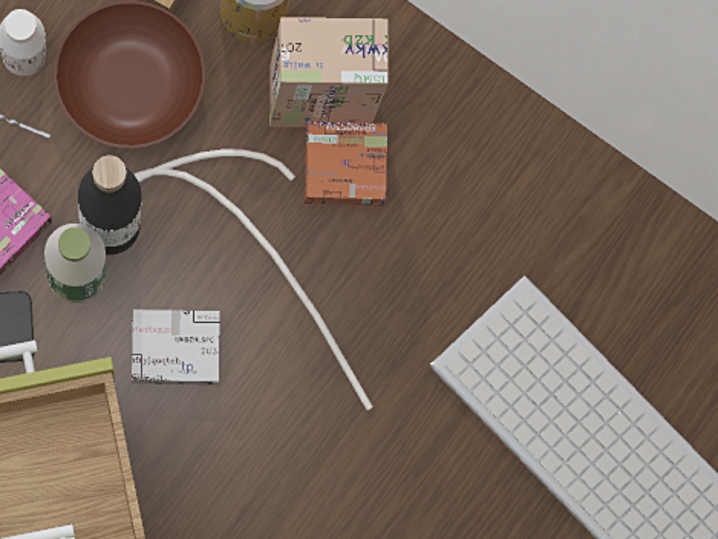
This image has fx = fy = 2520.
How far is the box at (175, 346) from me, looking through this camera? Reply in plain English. It's 8.1 ft away.
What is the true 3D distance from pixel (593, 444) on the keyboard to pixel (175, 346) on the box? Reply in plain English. approx 1.4 ft
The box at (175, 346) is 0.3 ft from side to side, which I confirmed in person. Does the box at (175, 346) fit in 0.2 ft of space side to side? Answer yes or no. no
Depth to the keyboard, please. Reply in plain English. 8.8 ft.
